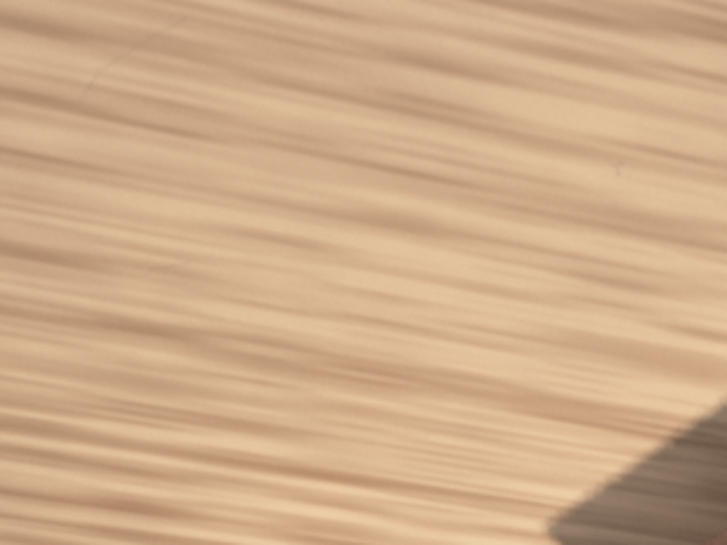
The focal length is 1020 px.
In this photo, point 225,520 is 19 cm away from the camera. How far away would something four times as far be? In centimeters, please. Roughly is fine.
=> 76 cm
